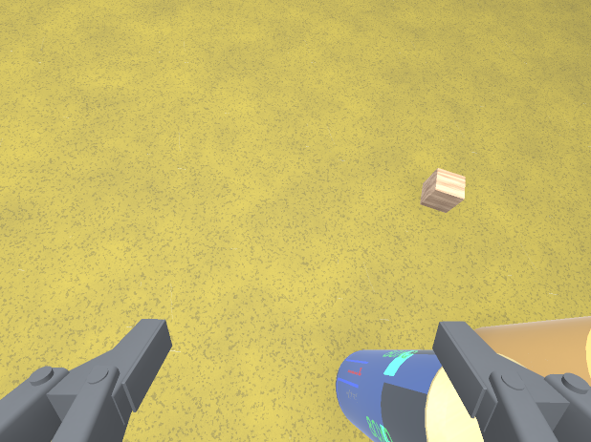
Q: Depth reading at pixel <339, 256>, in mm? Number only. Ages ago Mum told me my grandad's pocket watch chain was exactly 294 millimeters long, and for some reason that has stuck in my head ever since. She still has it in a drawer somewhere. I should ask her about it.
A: 250
